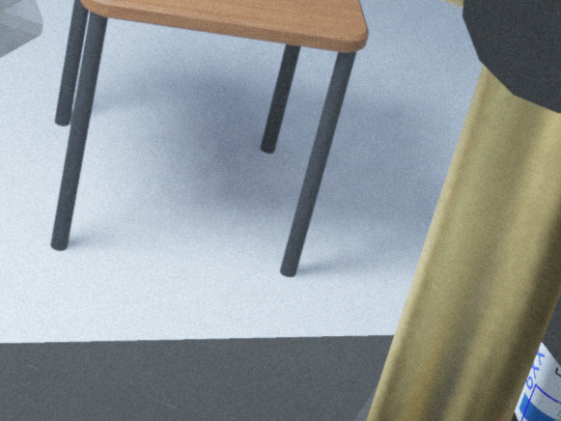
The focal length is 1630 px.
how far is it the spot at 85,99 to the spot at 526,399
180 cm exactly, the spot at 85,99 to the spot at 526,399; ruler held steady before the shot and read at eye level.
180 cm
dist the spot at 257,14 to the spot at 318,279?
approximately 59.5 cm
